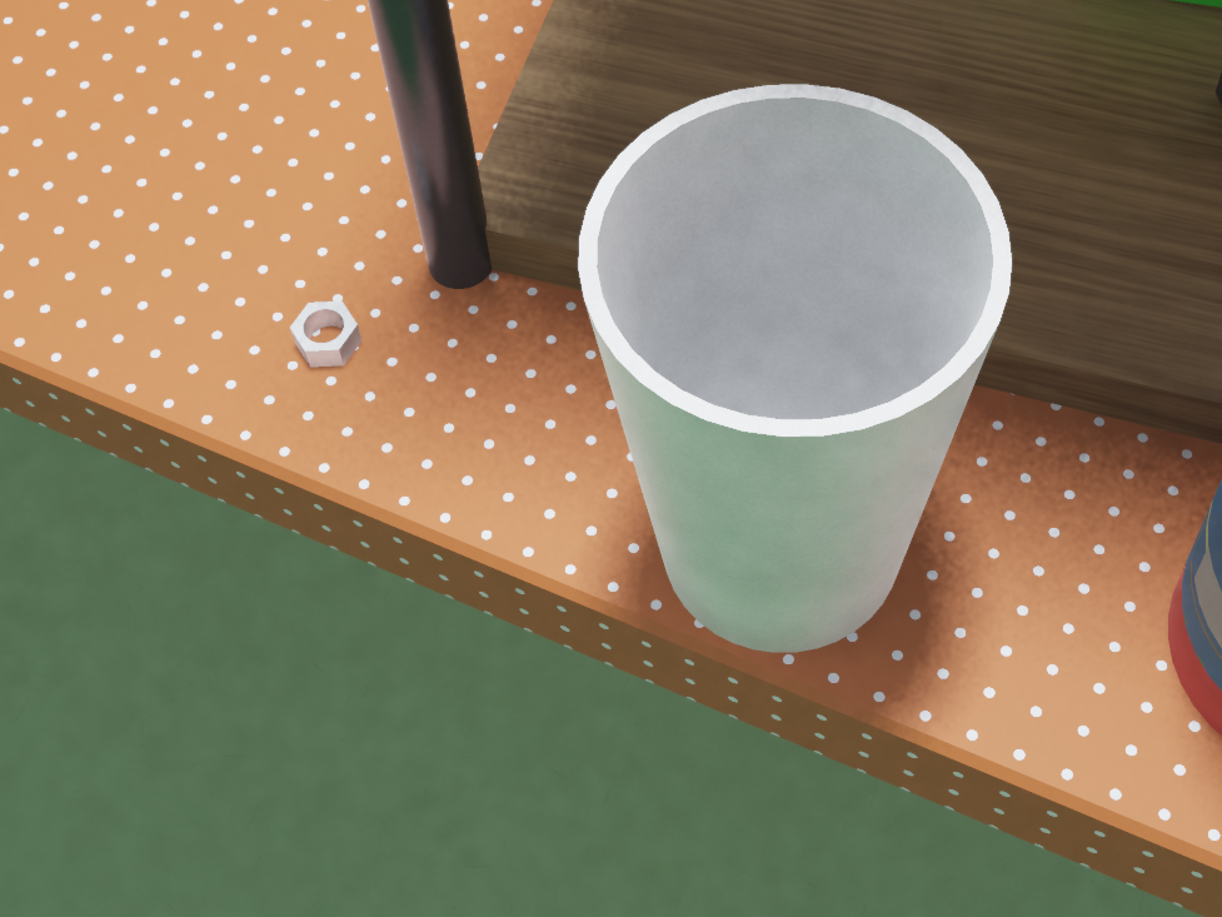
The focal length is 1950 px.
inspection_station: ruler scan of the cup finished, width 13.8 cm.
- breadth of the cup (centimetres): 13.8
